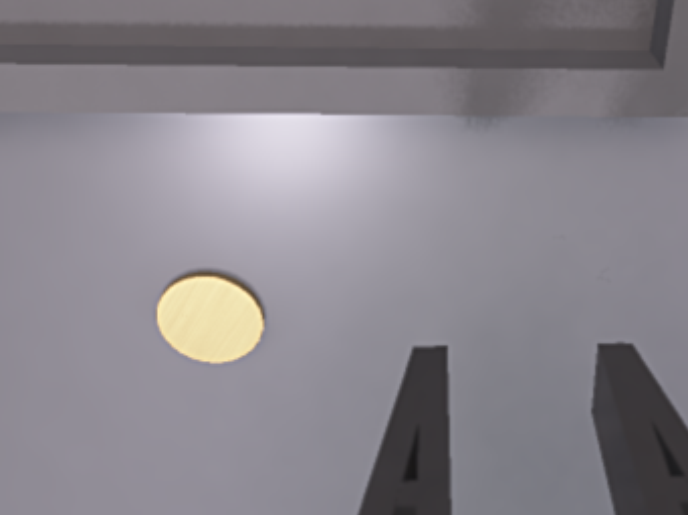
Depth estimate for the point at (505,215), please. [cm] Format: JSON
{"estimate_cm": 16}
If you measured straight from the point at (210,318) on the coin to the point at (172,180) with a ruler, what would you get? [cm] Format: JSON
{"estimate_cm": 3}
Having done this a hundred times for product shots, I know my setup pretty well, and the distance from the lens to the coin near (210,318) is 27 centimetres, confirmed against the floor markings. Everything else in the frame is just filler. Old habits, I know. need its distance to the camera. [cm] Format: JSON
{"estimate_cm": 27}
